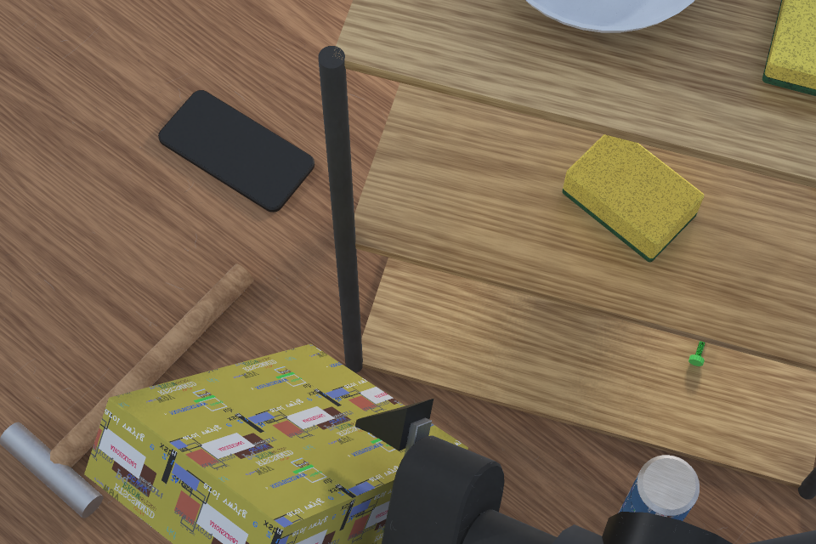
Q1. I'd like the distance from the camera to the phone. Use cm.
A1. 150 centimetres

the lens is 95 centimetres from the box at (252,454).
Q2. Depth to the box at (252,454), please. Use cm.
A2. 95 centimetres

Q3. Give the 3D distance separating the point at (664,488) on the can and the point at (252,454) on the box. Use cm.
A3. 43 centimetres

